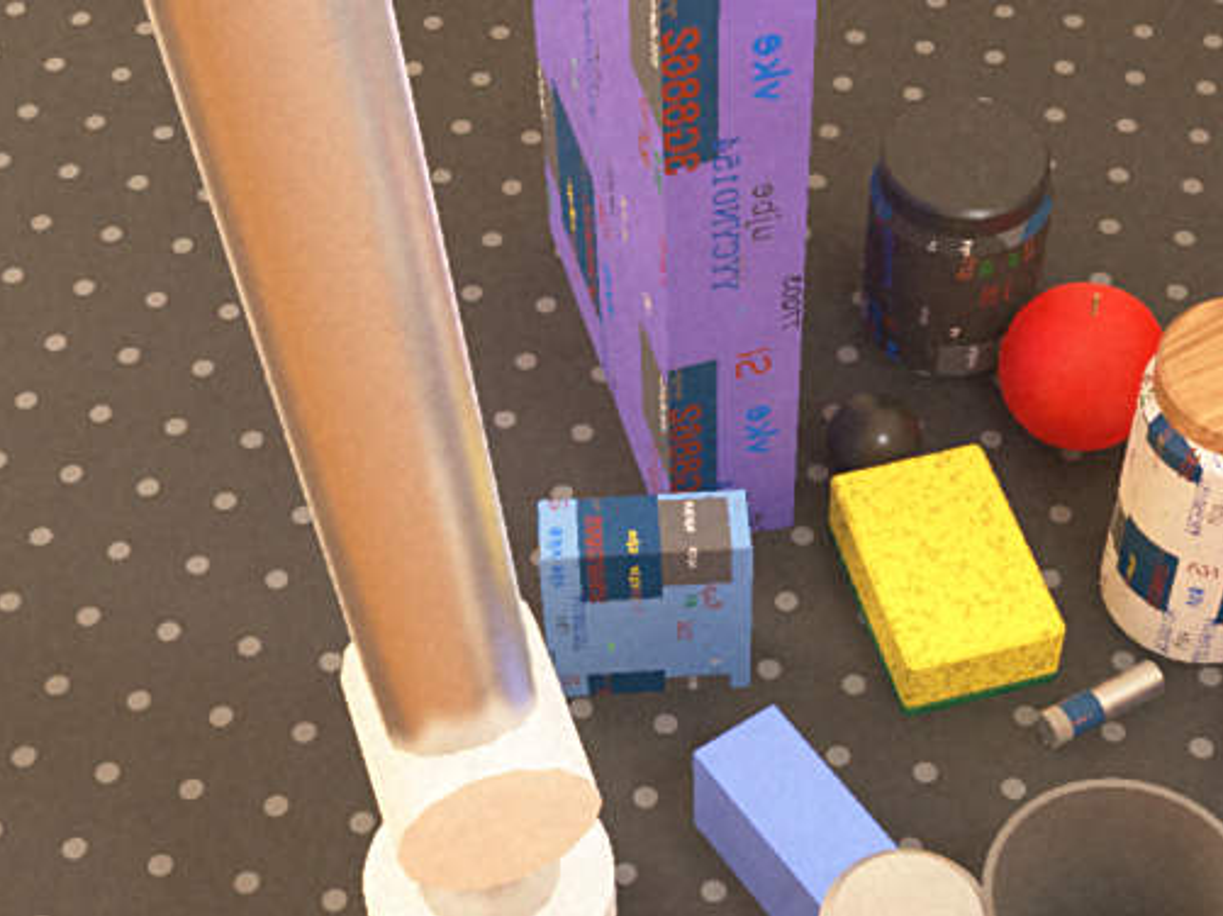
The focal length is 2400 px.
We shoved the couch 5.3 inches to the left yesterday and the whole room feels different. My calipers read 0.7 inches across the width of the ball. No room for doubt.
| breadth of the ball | 0.7 inches |
